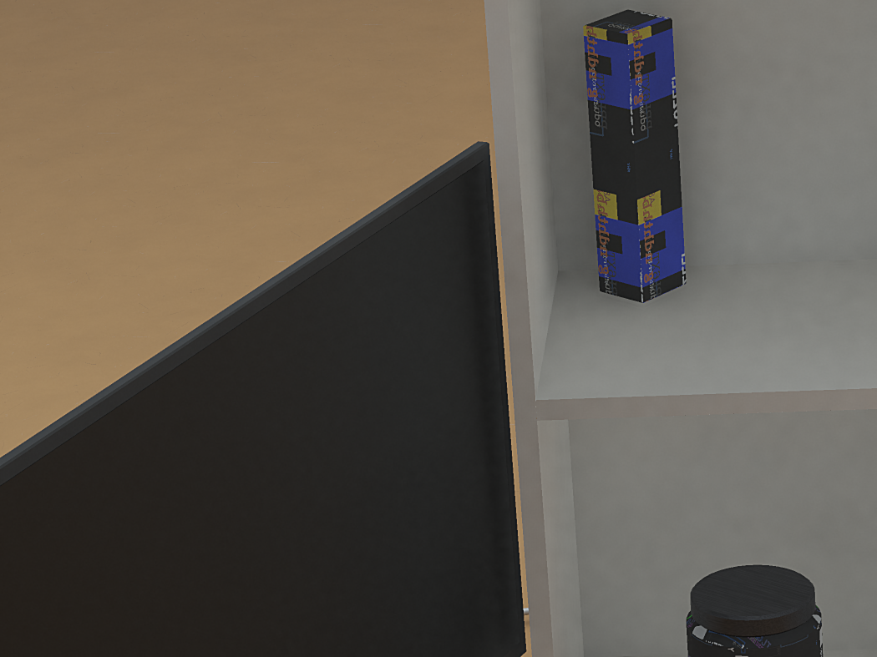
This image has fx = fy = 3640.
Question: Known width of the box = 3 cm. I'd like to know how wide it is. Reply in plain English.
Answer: 3 cm

